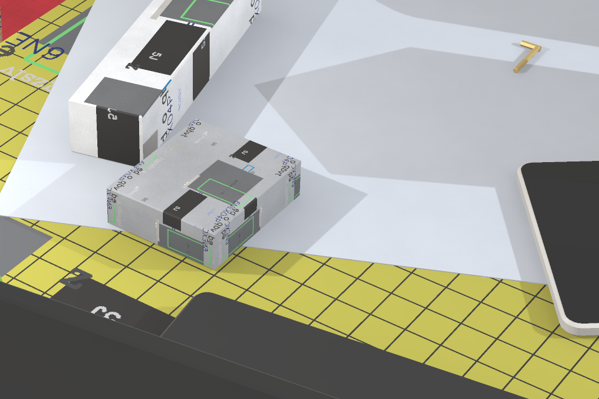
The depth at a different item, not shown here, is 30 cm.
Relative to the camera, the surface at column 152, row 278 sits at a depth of 102.3 cm.
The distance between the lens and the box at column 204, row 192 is 104.3 cm.
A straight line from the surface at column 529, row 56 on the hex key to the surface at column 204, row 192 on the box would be 26.9 cm long.
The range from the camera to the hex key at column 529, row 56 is 120.6 cm.
